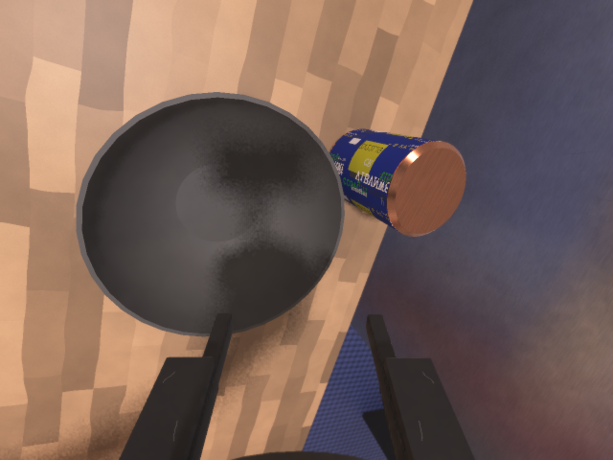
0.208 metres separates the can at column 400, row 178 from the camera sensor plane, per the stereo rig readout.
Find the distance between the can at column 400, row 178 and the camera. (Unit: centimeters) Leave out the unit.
20.8
